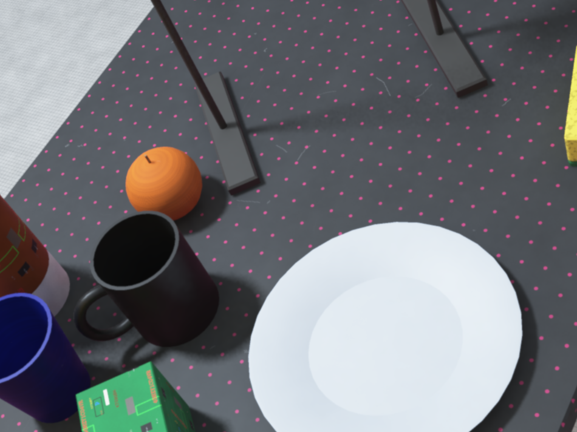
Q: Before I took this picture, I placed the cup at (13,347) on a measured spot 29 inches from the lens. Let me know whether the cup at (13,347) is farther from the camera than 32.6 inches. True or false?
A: false
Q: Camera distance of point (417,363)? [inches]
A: 26.3 inches from the camera.
